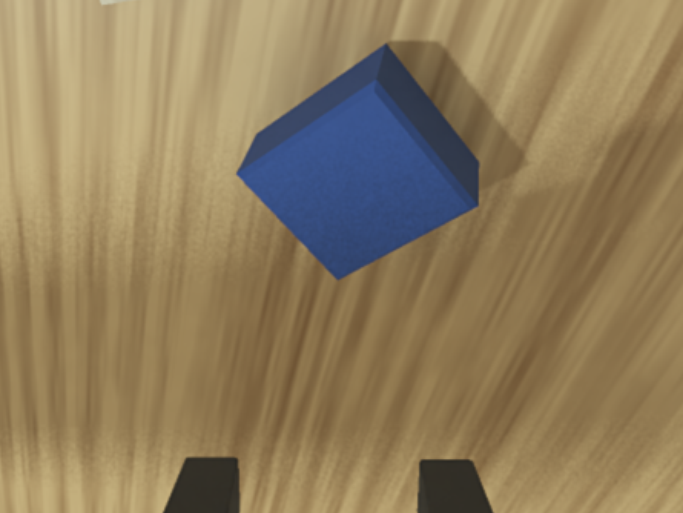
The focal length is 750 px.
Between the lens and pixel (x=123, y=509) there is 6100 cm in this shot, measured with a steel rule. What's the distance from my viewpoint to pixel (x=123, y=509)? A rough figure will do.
That 6100 cm doesn't fit this picture. I'd estimate 28 cm.
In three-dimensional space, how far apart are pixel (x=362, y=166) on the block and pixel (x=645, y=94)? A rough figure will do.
Around 6 cm, point to point.
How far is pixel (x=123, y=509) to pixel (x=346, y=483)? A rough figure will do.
Looks like 9 cm.
